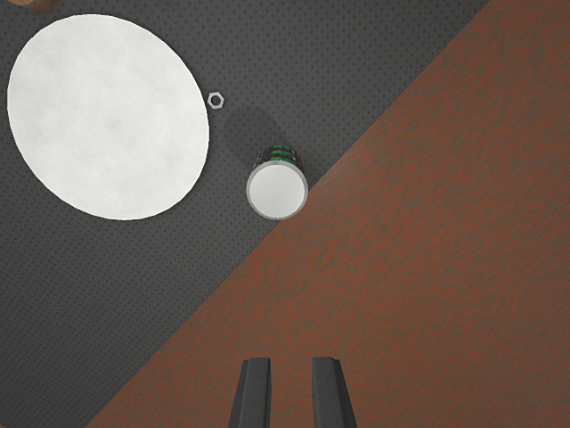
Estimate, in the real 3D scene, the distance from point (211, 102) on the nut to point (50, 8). About 0.212 meters.
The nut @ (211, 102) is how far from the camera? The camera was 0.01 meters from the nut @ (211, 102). About 0.439 meters, going by the photo. Is 0.01 meters a typo?
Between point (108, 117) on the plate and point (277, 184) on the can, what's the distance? About 0.261 meters.
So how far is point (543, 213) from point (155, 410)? About 2.108 meters.
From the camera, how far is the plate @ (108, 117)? About 0.449 meters.
